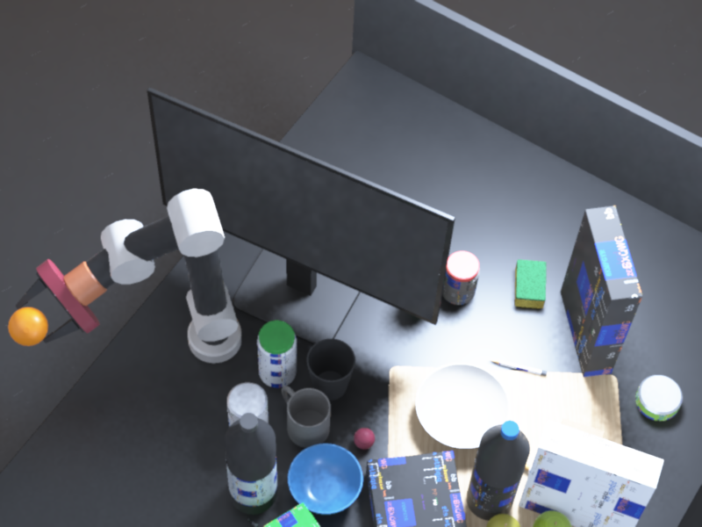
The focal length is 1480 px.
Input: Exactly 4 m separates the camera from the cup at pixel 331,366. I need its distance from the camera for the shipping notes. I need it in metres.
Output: 4 m
